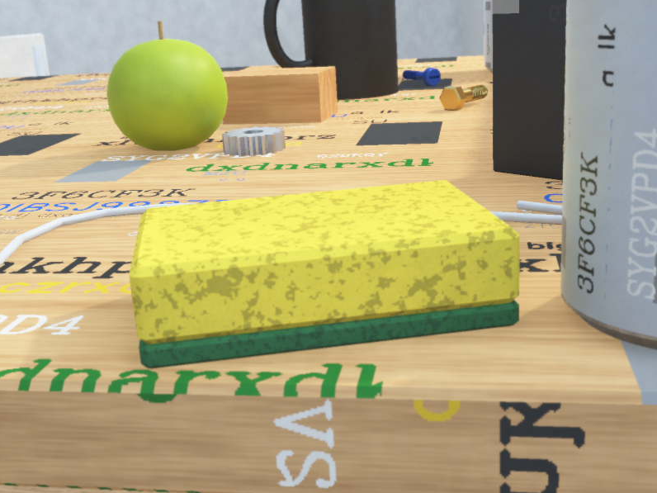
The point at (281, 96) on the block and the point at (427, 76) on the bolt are 19 cm apart.
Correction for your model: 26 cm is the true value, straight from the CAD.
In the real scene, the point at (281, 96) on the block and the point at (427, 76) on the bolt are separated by 26 cm, point to point.
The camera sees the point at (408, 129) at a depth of 71 cm.
